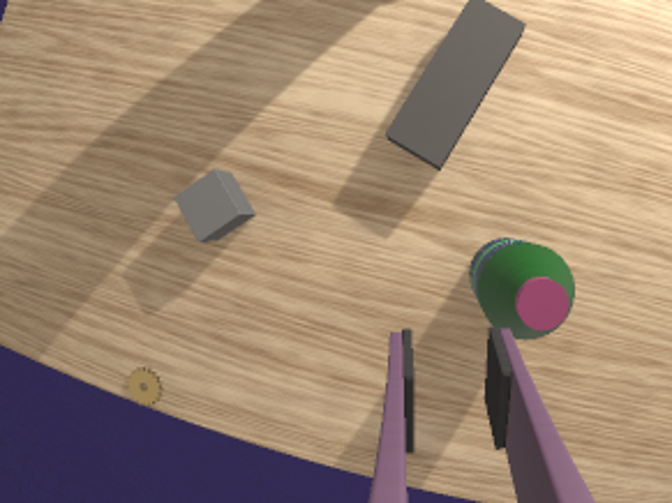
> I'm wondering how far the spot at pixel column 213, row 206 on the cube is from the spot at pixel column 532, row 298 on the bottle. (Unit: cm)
30.2 cm.
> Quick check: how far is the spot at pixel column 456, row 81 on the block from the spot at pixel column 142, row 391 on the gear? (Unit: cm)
43 cm.
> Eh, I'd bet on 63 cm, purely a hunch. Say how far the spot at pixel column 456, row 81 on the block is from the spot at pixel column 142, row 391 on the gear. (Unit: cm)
43 cm.
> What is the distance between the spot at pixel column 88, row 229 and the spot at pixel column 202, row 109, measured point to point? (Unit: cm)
17.6 cm.
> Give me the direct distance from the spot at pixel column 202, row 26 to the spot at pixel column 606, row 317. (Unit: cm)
48.5 cm.
